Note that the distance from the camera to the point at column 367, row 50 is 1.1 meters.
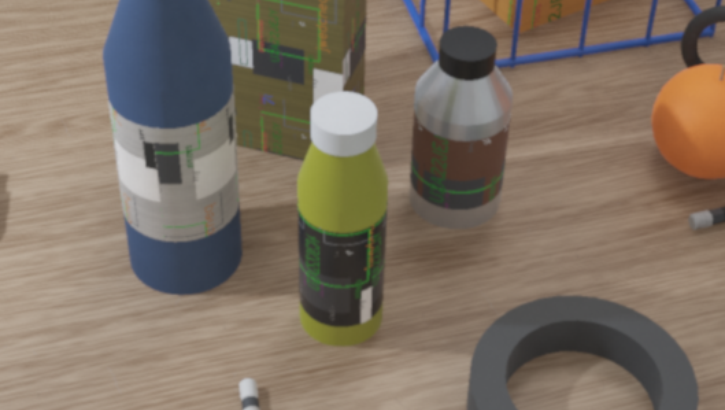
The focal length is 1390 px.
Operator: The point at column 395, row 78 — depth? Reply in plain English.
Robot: Along the camera's viewing axis, the point at column 395, row 78 is 1.075 meters out.
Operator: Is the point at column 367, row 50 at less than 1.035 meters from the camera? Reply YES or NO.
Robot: NO
